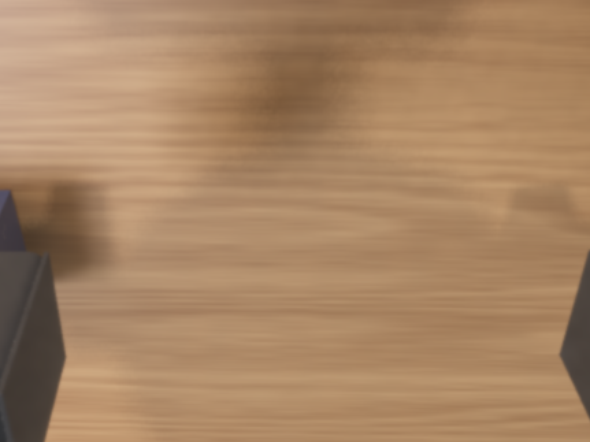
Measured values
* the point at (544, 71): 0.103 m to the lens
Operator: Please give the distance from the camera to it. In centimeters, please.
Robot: 10.3 cm.
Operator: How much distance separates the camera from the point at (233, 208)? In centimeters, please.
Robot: 11.4 cm.
